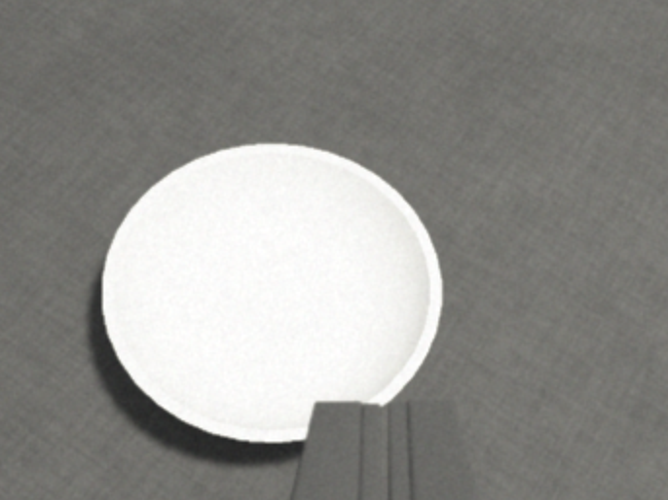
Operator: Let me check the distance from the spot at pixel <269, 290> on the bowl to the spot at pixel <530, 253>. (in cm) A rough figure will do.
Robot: 8
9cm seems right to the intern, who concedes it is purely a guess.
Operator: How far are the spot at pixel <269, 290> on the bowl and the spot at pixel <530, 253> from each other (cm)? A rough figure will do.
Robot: 8
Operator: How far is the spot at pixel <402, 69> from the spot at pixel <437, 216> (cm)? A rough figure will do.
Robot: 6
